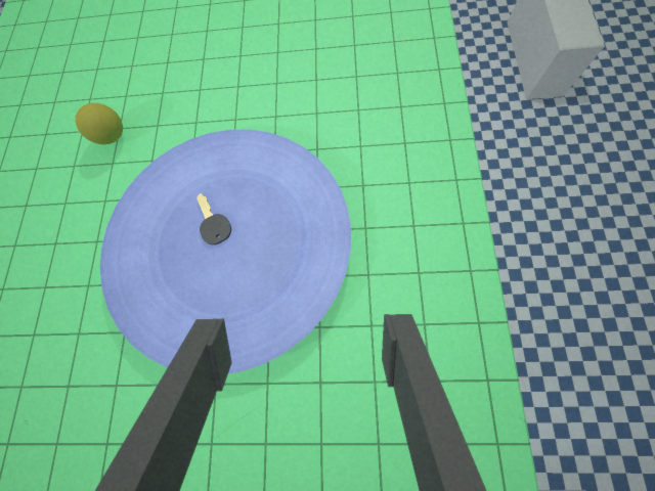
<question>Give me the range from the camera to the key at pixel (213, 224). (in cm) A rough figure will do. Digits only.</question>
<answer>30</answer>
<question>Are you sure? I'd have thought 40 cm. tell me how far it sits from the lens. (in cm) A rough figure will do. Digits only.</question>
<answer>30</answer>
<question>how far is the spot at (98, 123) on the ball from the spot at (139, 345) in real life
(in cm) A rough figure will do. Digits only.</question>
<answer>22</answer>
